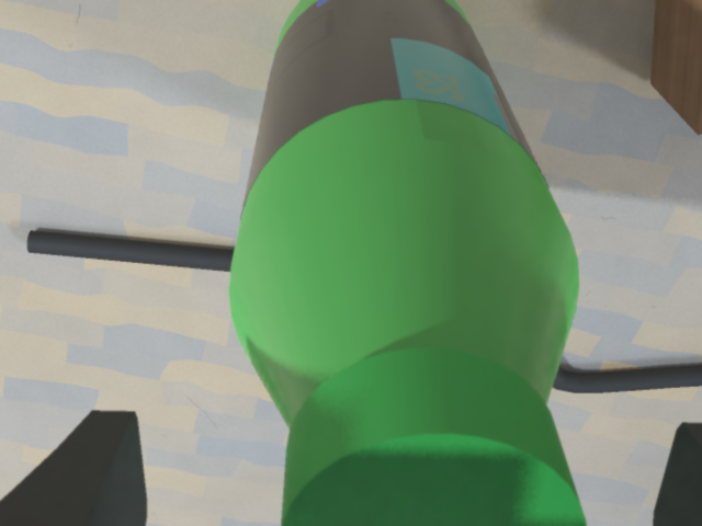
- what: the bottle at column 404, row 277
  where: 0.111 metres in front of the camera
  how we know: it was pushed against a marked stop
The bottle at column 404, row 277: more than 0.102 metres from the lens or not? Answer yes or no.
yes
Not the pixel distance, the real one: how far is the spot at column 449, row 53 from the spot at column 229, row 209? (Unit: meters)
0.109 metres
